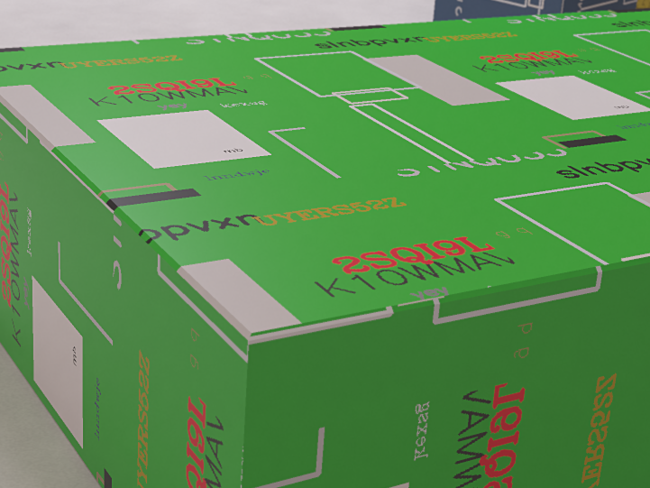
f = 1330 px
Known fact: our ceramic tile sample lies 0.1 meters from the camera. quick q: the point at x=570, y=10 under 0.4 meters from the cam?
No
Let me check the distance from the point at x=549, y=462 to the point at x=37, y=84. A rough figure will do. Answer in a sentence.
As the crow flies, the point at x=549, y=462 to the point at x=37, y=84 is 0.15 meters.
